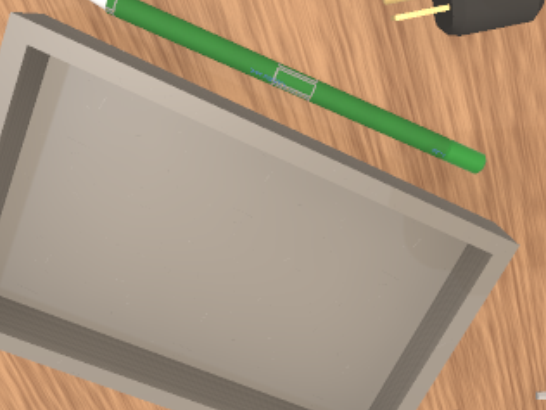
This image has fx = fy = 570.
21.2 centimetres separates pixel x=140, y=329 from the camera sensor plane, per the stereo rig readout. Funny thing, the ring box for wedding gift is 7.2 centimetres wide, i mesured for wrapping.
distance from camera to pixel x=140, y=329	21.2 centimetres.
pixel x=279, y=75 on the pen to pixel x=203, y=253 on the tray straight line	6.8 centimetres.
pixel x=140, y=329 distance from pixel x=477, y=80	14.9 centimetres.
